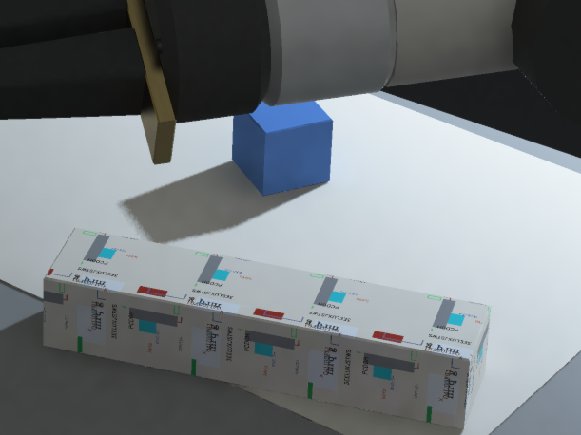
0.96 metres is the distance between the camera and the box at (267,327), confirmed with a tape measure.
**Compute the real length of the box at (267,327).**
0.14 metres

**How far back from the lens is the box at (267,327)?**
0.96 metres

